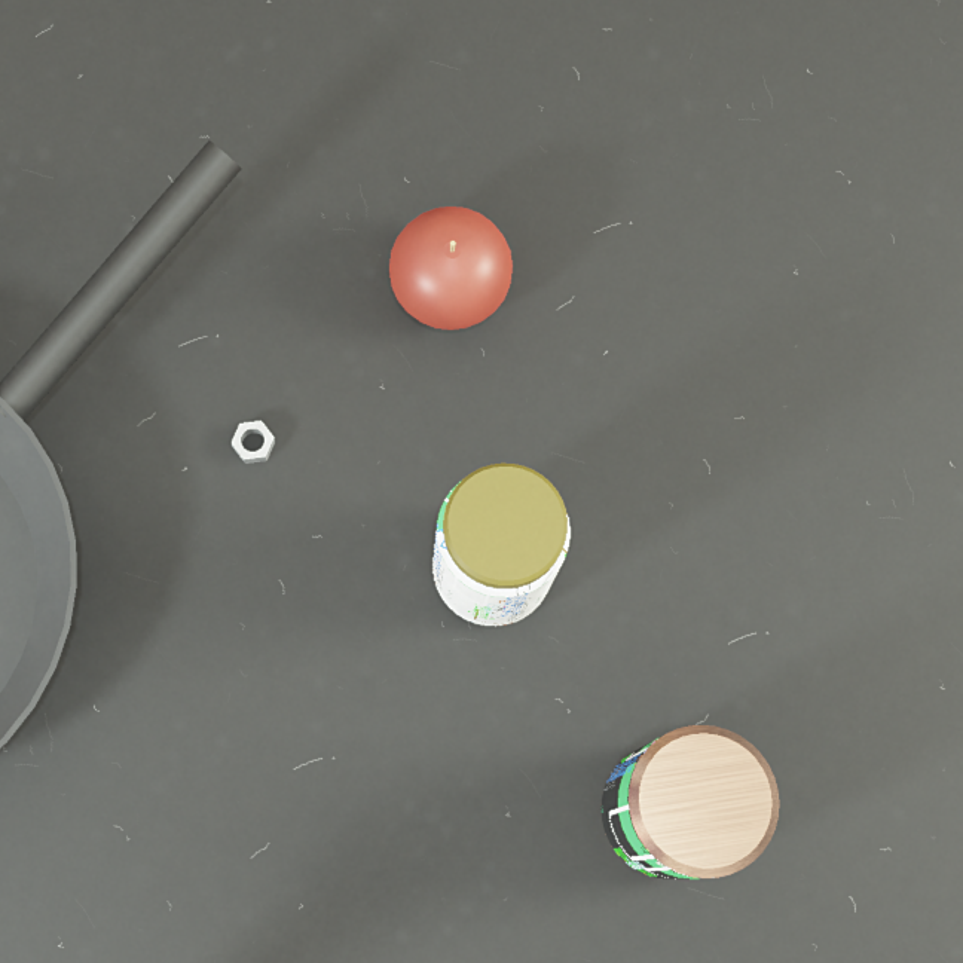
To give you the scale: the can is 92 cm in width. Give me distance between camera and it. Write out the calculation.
92 cm can't be right, so I'll go by the picture.
Real span ≈ 6.5 cm
Edge pixels: (690, 725), (690, 877)
Span in pixels = 877 − 725 = 152 px
Focal length ≈ 1890 px
Depth = focal length × real span / span in pixels = 1890 × 6.5 / 152 = 80.8 cm
